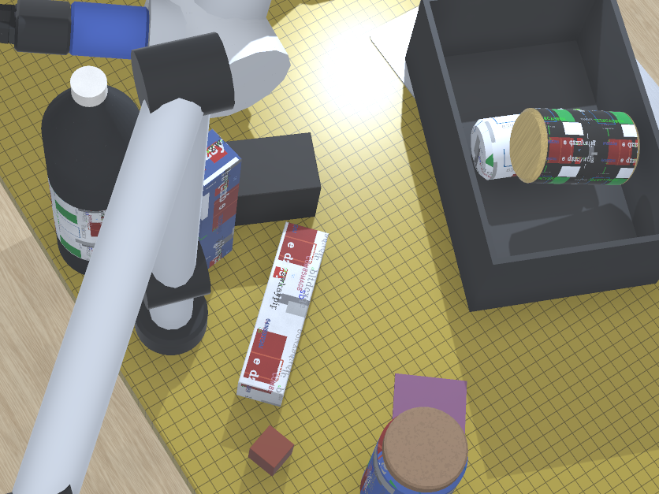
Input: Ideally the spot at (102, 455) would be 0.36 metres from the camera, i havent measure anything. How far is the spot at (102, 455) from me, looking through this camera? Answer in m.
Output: 2.22
